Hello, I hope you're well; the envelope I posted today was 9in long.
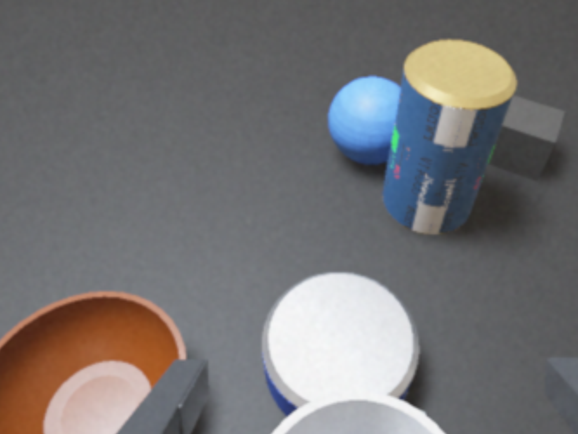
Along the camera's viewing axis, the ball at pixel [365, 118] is 15in out.
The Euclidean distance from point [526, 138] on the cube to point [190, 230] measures 10in.
